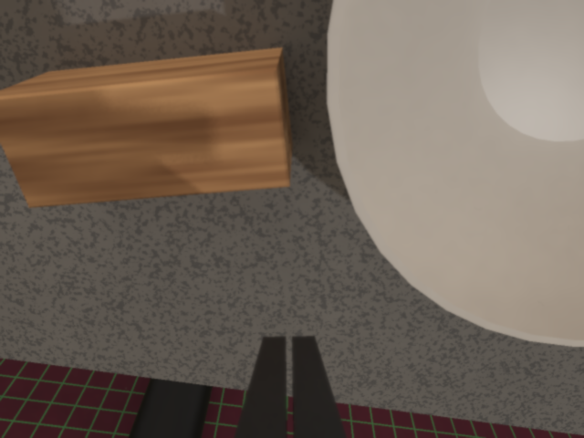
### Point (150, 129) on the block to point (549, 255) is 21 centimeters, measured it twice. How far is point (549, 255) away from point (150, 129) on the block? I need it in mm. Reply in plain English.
It comes to 210 mm.

